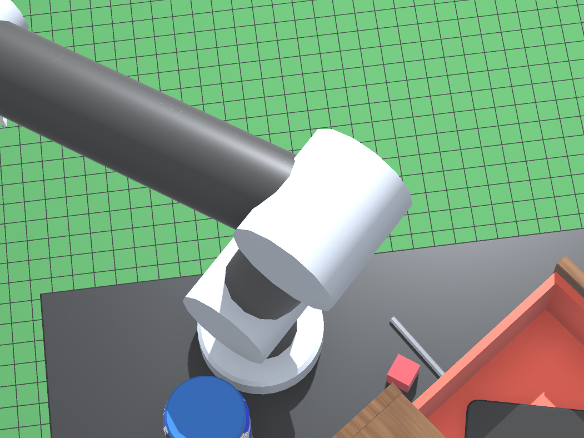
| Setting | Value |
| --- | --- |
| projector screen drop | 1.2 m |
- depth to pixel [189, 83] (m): 2.79
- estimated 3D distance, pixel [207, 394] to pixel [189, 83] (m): 1.21
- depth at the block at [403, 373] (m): 1.75
